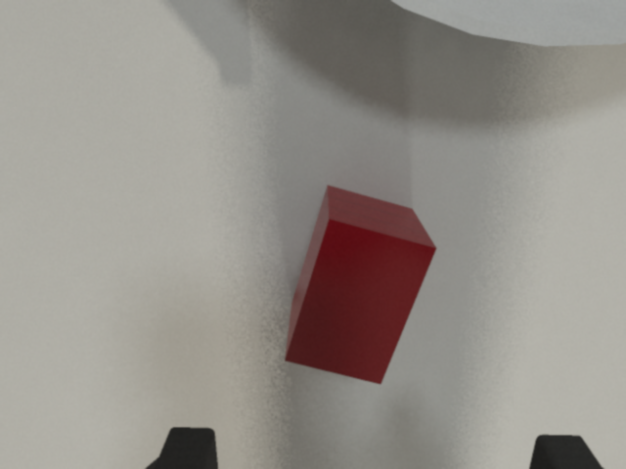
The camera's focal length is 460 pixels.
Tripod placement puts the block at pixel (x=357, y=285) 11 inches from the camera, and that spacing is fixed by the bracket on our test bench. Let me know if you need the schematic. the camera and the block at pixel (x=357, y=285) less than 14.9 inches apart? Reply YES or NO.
YES.

